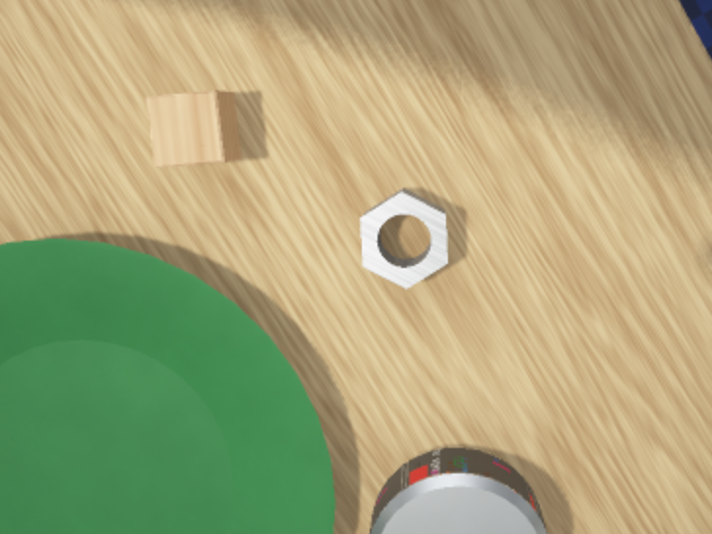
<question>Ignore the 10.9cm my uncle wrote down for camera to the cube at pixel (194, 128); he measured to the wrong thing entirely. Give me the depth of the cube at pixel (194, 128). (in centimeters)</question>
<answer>32.1cm, roughly.</answer>
